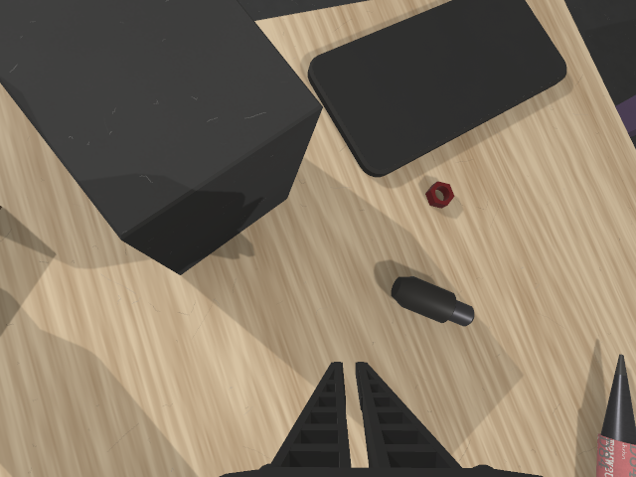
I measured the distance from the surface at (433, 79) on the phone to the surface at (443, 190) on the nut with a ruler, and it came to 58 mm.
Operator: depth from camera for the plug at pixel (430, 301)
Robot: 166 mm
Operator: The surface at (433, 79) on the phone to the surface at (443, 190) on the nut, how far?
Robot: 58 mm
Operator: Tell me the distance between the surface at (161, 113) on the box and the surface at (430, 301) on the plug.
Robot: 127 mm
